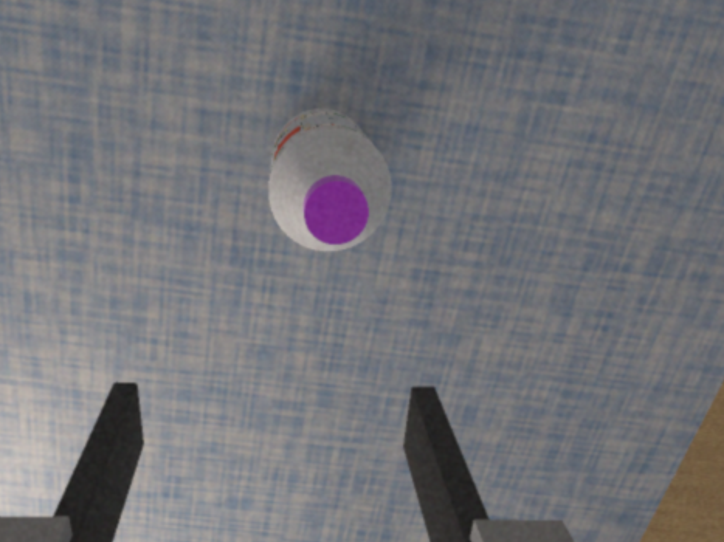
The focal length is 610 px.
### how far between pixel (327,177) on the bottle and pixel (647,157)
25.4 centimetres

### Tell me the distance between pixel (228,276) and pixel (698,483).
180.4 centimetres

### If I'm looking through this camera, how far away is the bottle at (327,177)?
28.7 centimetres

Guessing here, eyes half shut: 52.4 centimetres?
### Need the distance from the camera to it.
28.7 centimetres

